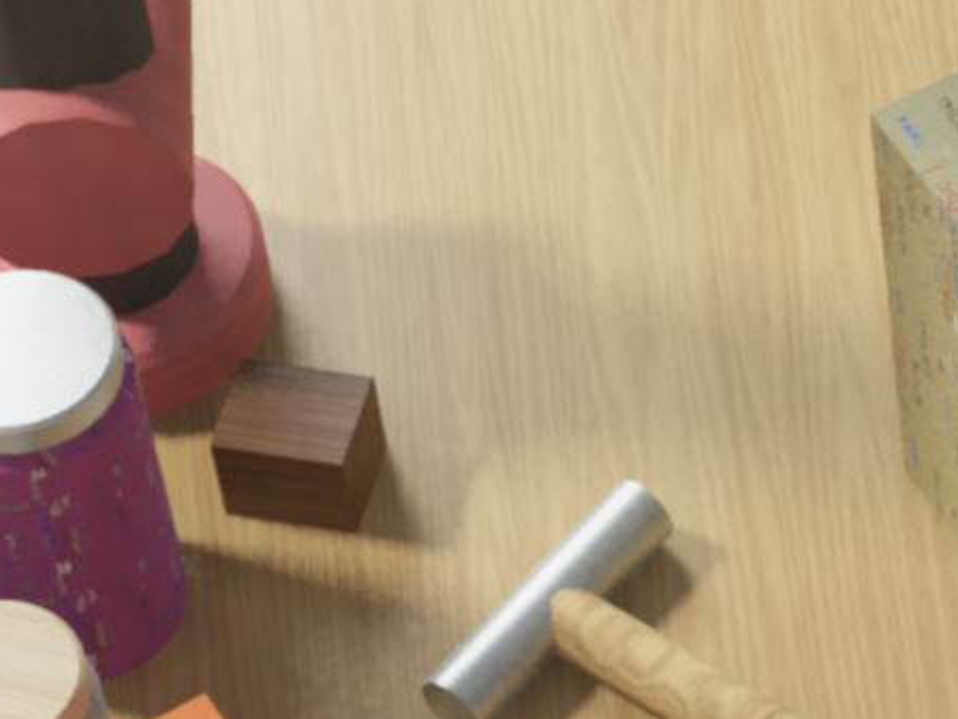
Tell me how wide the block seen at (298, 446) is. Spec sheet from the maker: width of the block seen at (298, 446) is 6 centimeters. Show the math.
Real size = 6.0 cm (your figure)
Answer: 6.0 cm
